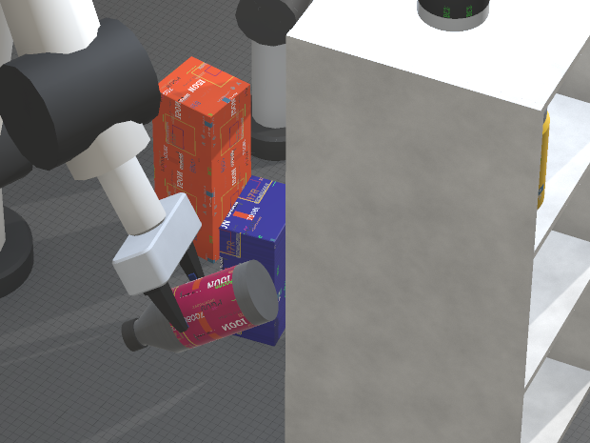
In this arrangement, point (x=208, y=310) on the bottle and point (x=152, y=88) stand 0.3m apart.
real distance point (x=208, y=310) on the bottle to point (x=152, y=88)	0.3m.
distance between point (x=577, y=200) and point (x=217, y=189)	0.6m.
